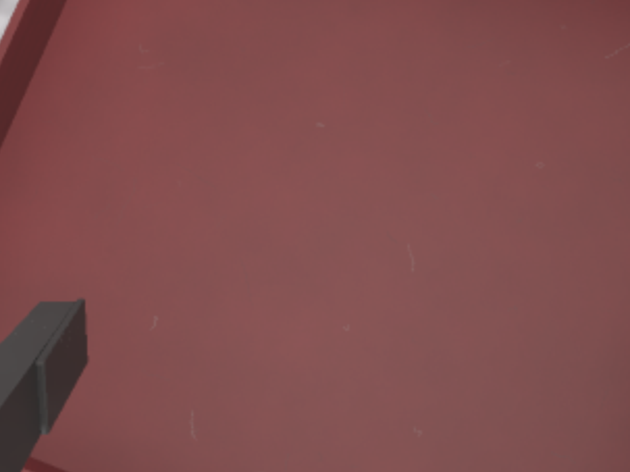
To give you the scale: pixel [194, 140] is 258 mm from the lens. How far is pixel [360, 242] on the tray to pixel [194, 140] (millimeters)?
52 mm

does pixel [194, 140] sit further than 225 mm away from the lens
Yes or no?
yes

